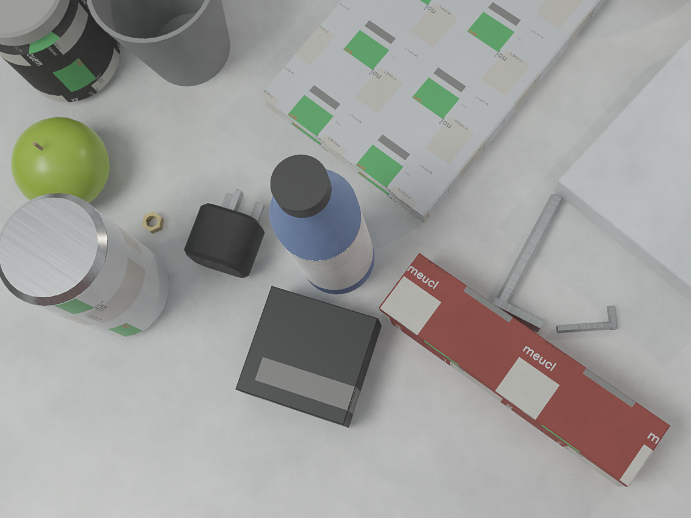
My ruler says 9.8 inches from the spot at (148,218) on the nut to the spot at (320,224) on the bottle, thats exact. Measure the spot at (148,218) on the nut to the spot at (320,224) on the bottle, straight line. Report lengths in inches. 9.8 inches.
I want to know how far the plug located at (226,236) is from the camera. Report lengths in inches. 28.4 inches.
